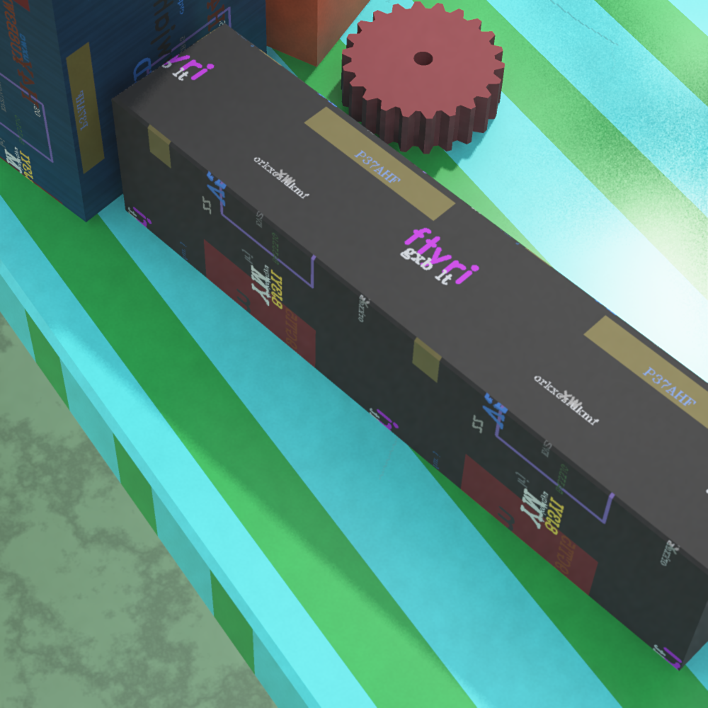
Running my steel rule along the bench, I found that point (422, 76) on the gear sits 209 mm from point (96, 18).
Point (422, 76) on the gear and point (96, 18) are 209 mm apart.
